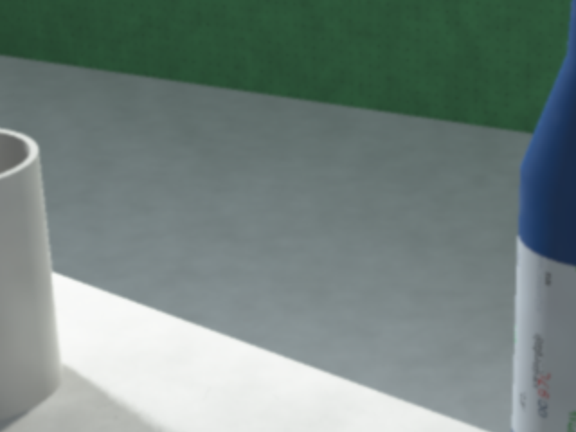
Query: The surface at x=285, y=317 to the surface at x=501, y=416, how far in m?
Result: About 0.557 meters
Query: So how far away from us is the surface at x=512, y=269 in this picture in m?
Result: About 3.043 meters
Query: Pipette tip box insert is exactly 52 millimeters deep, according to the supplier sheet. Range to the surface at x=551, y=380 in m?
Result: About 0.49 meters
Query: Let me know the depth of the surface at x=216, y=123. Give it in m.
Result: About 4.009 meters
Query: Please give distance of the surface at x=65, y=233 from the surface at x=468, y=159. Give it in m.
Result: About 1.029 meters
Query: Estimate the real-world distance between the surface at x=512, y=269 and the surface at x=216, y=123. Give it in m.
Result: About 1.222 meters
